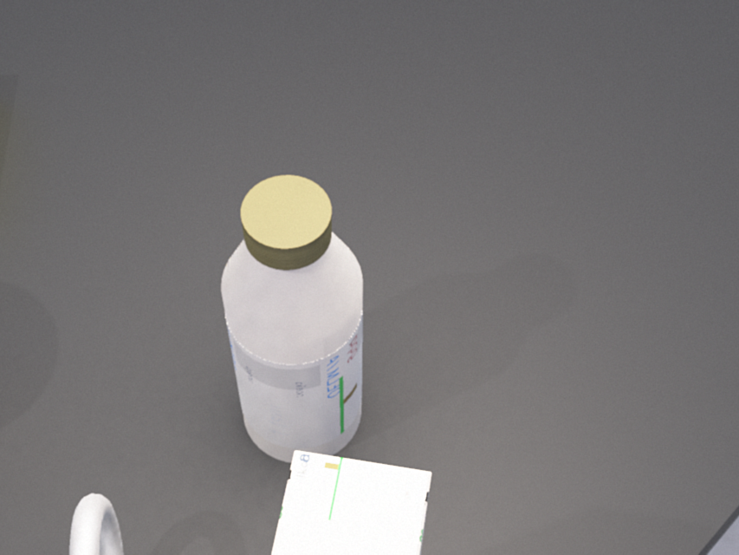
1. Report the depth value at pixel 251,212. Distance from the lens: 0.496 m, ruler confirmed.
0.496 m.
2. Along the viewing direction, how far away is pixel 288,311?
Around 0.516 m.
